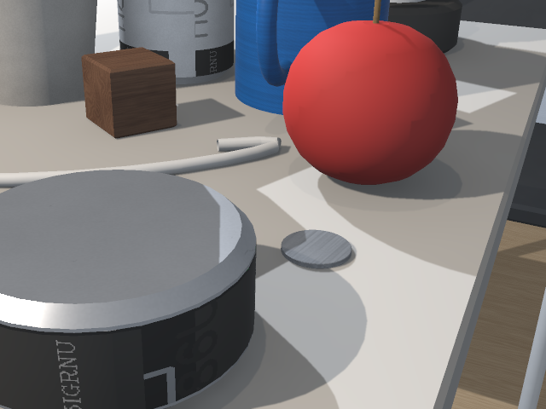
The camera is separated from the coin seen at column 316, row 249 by 25.6 centimetres.
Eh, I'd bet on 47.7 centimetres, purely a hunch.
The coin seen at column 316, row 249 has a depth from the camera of 25.6 centimetres.
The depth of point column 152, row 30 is 41.9 centimetres.
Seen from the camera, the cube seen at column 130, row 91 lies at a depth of 34.7 centimetres.
